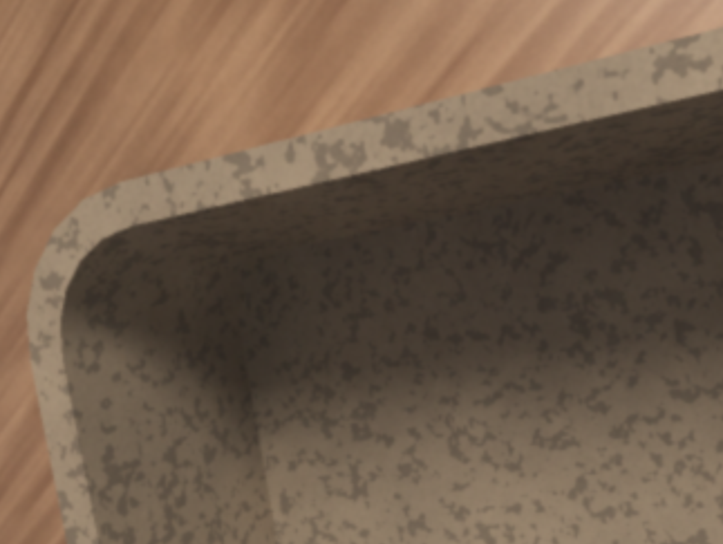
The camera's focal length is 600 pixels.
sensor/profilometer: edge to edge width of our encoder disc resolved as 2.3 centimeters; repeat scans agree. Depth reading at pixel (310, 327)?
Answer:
14.2 centimeters
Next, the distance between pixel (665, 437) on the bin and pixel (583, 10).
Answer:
8.7 centimeters
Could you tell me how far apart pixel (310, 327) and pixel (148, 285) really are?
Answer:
3.6 centimeters
